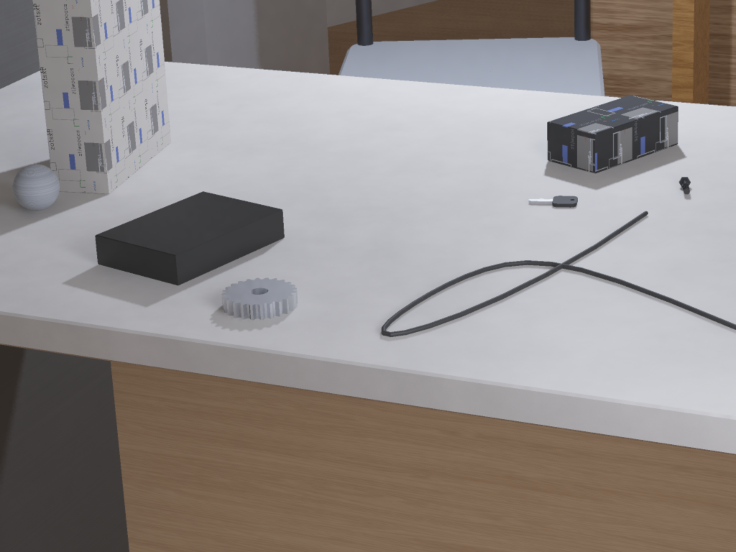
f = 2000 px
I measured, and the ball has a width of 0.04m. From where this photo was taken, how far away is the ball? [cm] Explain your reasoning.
Real size ≈ 4.0 cm (given)
Endpoints: (19, 170), (52, 203)
Size in the image = √((52 − 19)² + (203 − 170)²) = 47 px
Distance from the camera = focal length × real size / size in the image = 2000 × 4.0 / 47 = 170.2 cm
